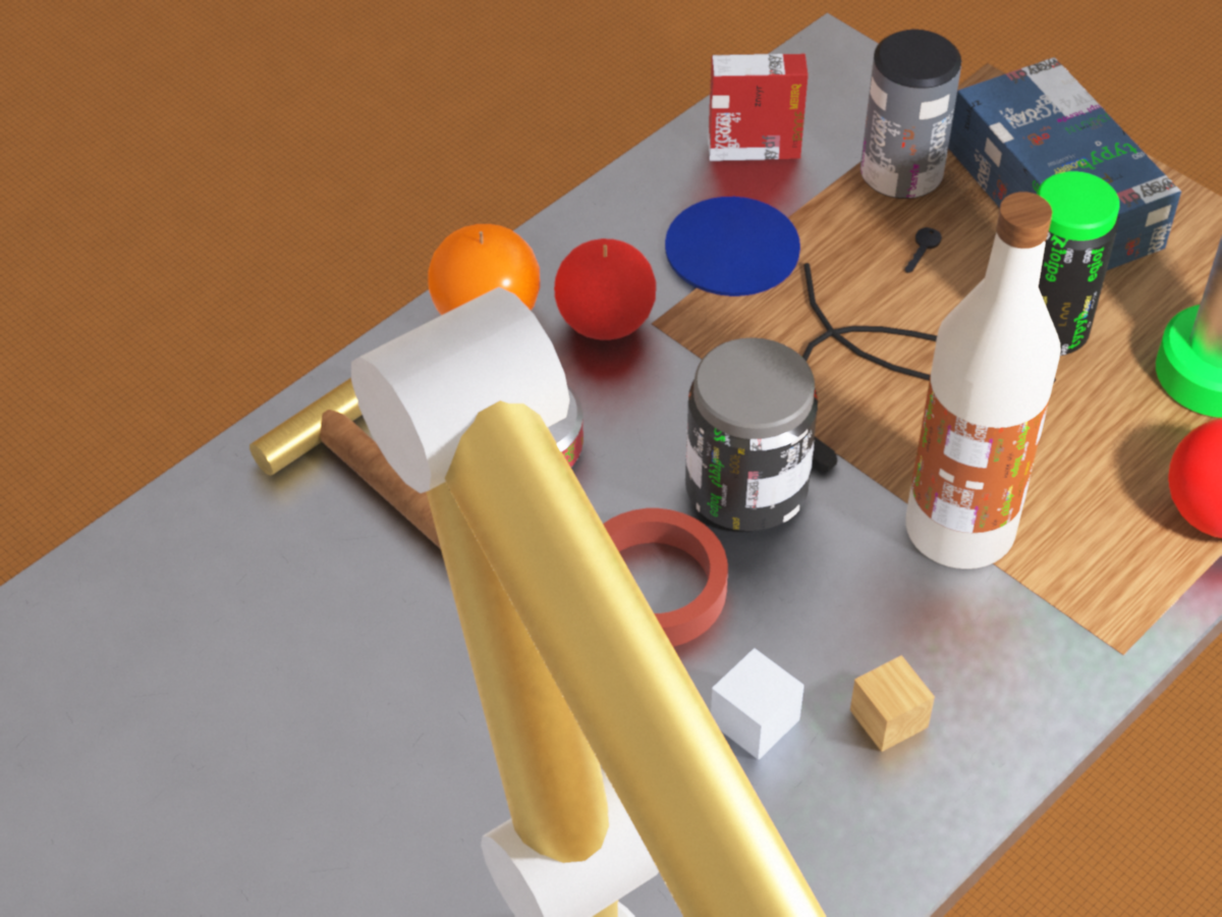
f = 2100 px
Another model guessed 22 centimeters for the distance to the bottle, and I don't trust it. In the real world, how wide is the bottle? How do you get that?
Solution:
Distance from the camera ≈ 130.7 cm
Edges: (932, 365), (1049, 393)
Span in pixels = √((1049 − 932)² + (393 − 365)²) = 120 px
Real span = distance from the camera × span in pixels / focal length = 130.7 × 120 / 2100 = 7.5 cm
